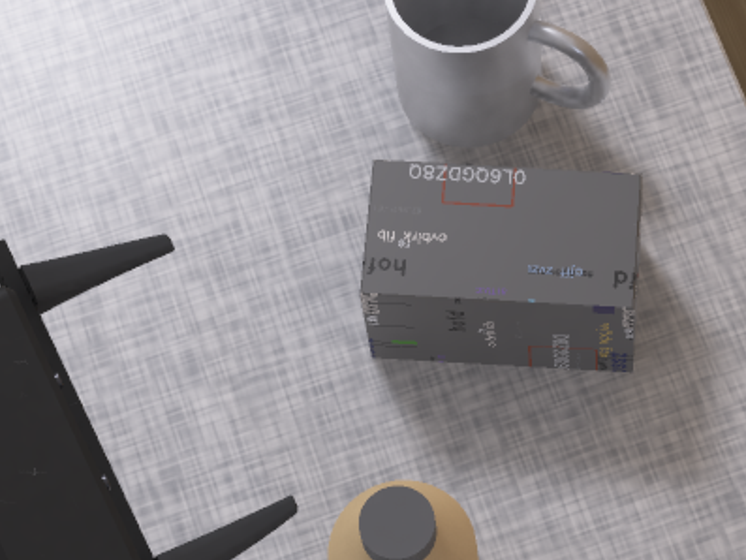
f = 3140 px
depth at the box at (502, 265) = 1.32 m.
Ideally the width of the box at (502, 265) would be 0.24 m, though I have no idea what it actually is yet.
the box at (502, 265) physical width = 0.12 m.
